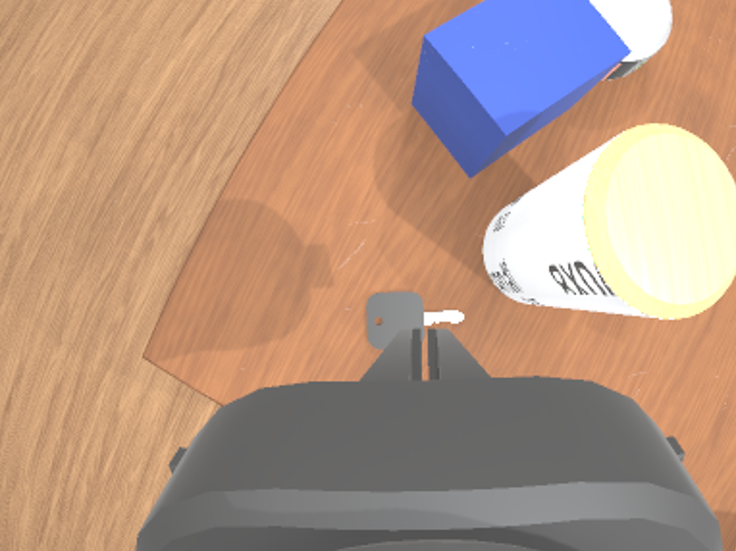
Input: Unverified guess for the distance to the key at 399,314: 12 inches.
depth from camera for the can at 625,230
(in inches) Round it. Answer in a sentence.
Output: The z-distance from the camera to the can at 625,230 is 4 inches.
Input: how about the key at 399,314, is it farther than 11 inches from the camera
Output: nope
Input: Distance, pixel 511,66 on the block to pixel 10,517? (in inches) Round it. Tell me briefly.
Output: Straight-line distance, pixel 511,66 on the block to pixel 10,517: 50 inches.
